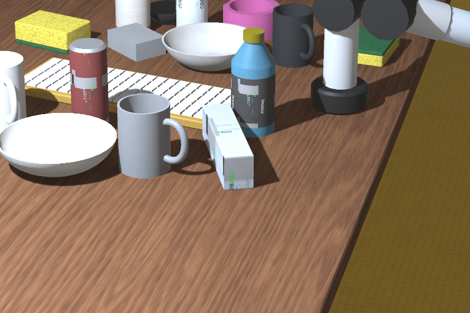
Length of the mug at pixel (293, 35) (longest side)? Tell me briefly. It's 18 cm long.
18 cm, as you mentioned.
